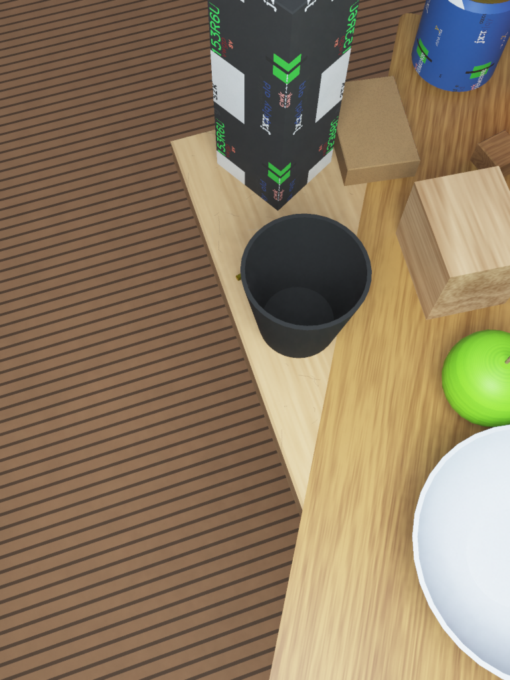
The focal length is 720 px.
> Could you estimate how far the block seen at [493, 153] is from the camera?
0.583 meters
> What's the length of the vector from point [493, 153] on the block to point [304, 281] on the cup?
0.192 meters
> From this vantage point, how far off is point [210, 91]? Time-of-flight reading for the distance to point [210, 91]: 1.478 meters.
1.478 meters
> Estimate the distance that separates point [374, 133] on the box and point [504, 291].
0.158 meters
